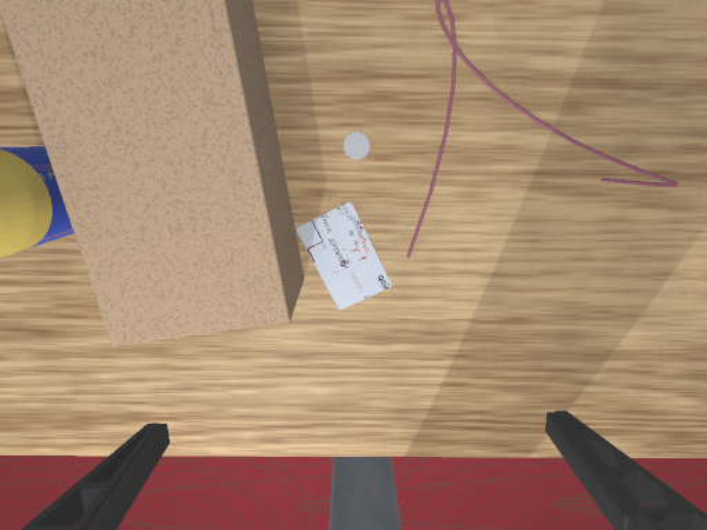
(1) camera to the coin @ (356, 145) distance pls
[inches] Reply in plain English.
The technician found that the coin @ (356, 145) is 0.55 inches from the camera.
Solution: Roughly 14.1 inches. The 0.55 inches figure must have the wrong number or unit.
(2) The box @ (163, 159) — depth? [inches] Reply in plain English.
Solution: Around 10.5 inches.
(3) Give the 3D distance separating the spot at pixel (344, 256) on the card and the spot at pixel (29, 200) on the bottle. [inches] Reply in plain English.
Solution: I'd say 8.9 inches.
